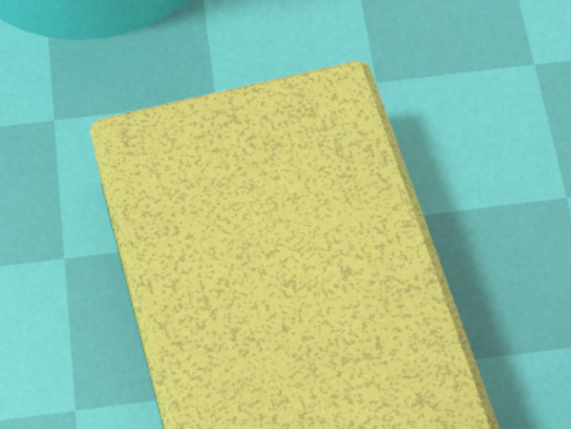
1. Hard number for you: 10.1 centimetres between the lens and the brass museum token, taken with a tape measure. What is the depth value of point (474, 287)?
About 38.8 centimetres.
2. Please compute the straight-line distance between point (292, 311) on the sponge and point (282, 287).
That's roughly 0.6 centimetres.
